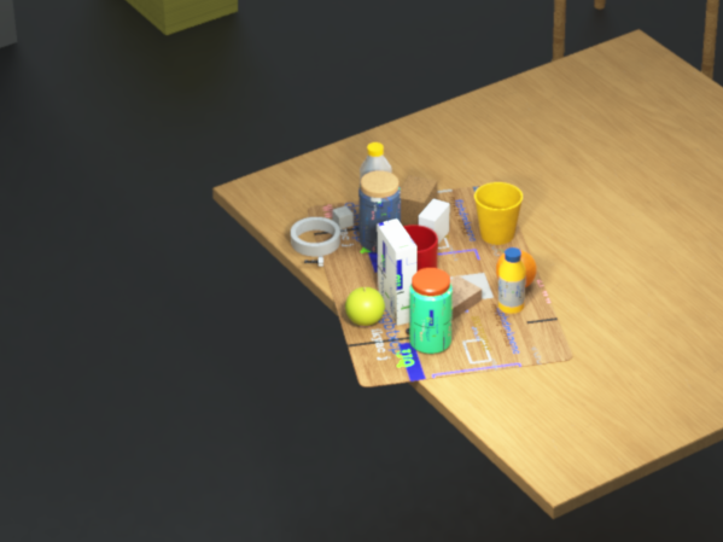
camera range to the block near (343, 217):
15.7 feet
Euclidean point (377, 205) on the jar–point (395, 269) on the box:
0.7 feet
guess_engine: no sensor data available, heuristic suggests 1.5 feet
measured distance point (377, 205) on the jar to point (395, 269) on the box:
0.7 feet
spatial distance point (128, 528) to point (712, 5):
6.6 feet
